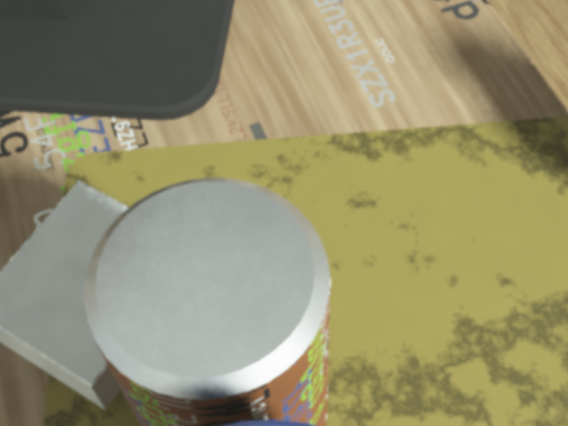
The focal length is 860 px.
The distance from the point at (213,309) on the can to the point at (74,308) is 0.125 metres.
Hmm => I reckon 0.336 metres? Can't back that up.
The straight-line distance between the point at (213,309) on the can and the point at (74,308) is 0.125 metres.
